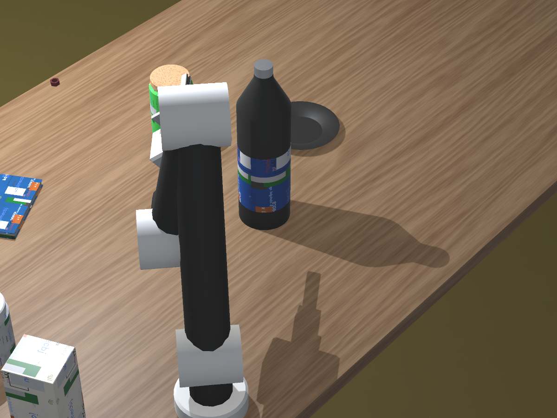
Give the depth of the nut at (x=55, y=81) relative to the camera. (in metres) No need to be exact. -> Depth: 2.5 m.
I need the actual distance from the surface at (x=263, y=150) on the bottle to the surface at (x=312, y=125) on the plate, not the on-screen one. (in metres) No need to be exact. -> Approximately 0.3 m.
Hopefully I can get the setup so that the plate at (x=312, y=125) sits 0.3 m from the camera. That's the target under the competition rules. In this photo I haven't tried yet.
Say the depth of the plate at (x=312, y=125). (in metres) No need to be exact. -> Somewhere near 2.4 m.
